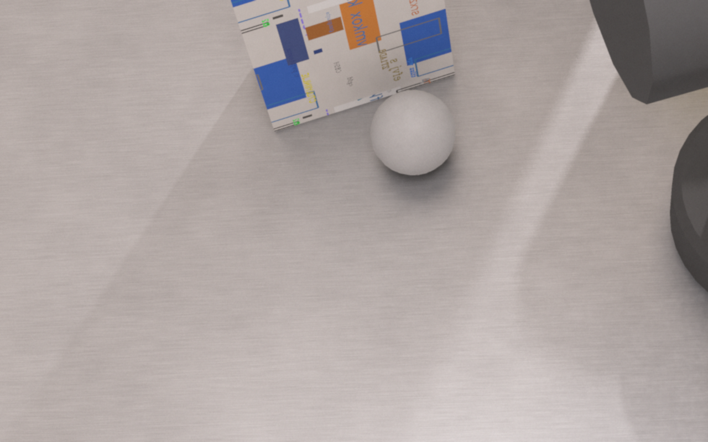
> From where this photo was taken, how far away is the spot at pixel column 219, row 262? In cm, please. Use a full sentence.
The range from the camera to the spot at pixel column 219, row 262 is 82.3 centimeters.
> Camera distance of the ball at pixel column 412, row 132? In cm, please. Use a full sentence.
The camera sees the ball at pixel column 412, row 132 at a depth of 79.8 centimeters.
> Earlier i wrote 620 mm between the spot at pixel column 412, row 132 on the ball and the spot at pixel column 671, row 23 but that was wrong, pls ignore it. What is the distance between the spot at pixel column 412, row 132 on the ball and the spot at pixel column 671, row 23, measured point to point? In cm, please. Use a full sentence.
The straight-line distance between the spot at pixel column 412, row 132 on the ball and the spot at pixel column 671, row 23 is 38.6 centimeters.
